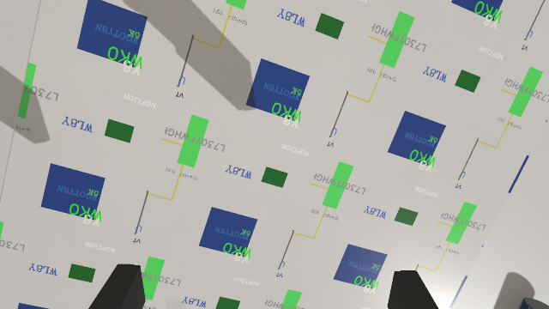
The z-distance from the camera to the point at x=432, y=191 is 0.172 meters.
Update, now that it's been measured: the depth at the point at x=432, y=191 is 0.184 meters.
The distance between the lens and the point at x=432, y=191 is 0.184 meters.
